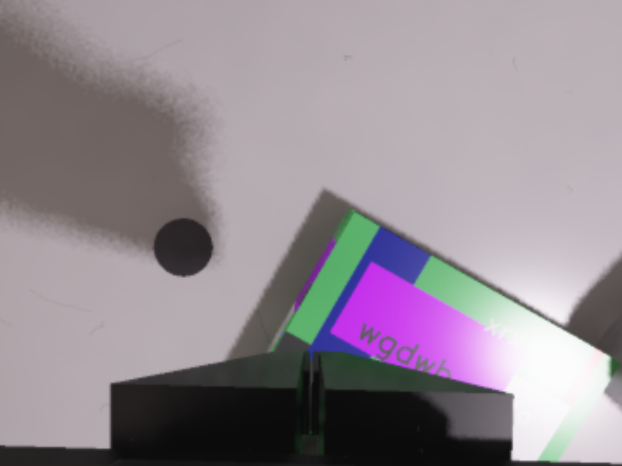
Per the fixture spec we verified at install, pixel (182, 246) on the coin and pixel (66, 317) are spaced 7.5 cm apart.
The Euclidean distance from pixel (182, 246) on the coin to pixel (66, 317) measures 7.5 cm.
